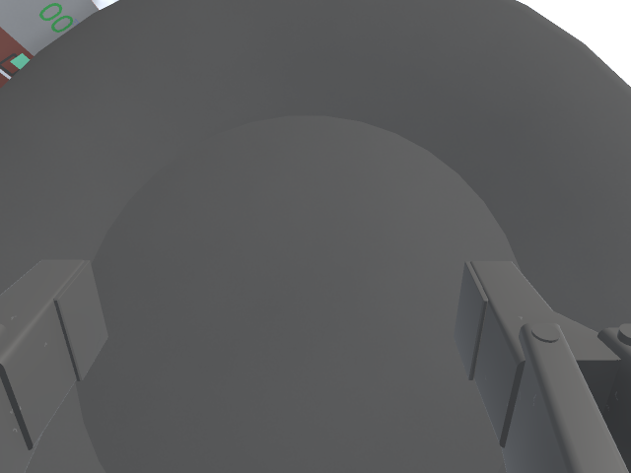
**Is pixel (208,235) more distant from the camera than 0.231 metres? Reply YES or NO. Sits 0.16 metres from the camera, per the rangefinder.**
NO

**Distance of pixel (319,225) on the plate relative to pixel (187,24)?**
0.077 metres

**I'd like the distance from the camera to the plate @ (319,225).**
0.157 metres

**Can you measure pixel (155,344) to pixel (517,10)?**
0.147 metres

